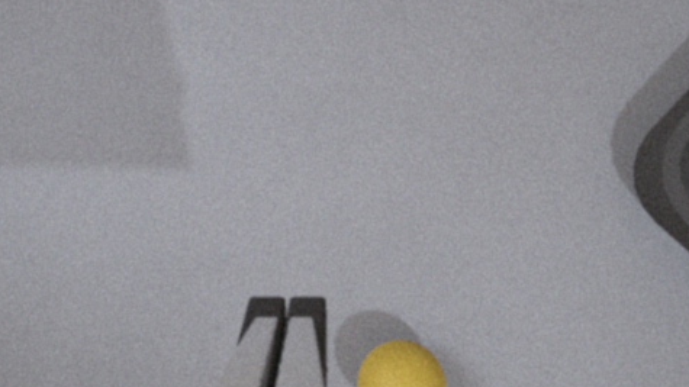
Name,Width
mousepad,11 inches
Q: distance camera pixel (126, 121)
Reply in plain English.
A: The depth of pixel (126, 121) is 11 inches.
